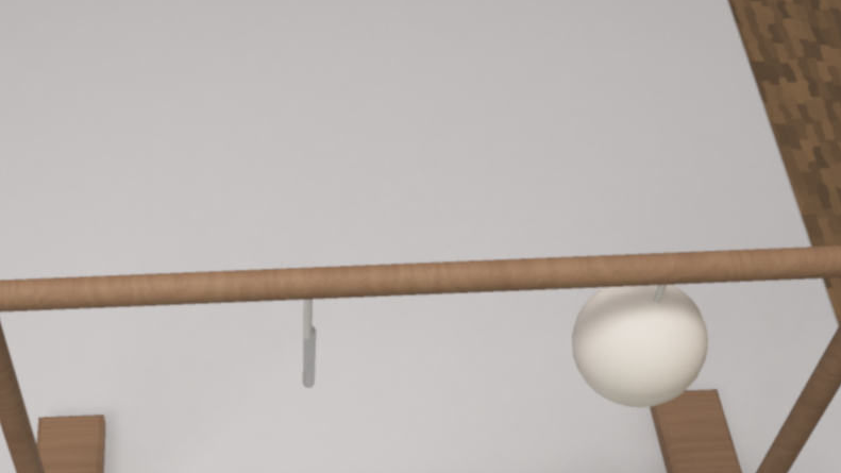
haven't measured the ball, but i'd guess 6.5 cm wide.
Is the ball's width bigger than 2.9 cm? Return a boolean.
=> true
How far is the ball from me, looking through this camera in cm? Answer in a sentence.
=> The camera sees the ball at a depth of 40.2 cm.
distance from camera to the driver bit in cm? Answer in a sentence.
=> The distance between the lens and the driver bit is 42.4 cm.
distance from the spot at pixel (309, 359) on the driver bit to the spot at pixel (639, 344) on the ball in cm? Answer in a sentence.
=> Going straight from the spot at pixel (309, 359) on the driver bit to the spot at pixel (639, 344) on the ball covers 10.4 cm.
